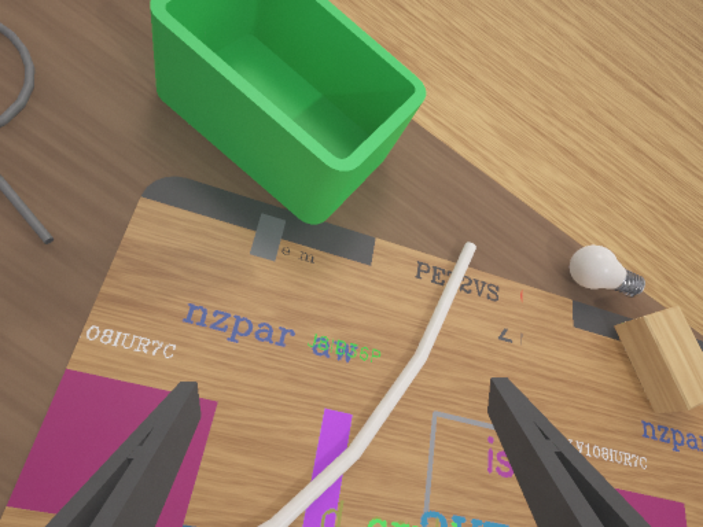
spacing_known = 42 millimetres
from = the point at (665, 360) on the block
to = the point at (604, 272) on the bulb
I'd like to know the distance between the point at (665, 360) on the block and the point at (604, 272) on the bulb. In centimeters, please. 4.2
